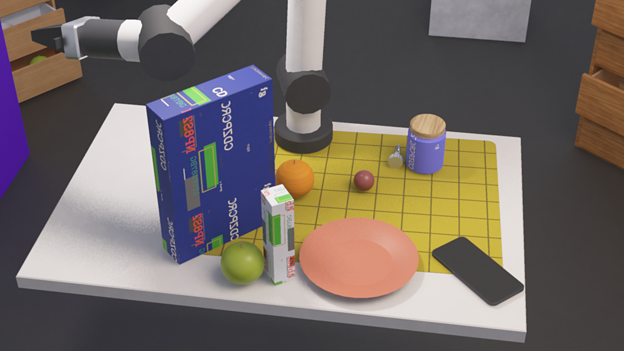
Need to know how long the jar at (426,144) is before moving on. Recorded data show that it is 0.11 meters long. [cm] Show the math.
True span ≈ 11.0 cm, as given
There's nothing to calculate: the length is 11.0 cm.
